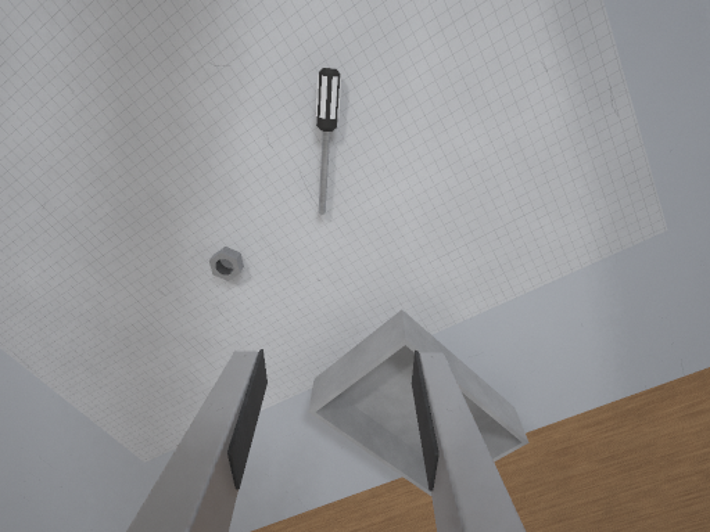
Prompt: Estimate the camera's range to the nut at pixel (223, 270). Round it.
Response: 37 cm

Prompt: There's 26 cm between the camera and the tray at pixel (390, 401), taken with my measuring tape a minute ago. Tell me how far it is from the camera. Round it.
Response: 26 cm

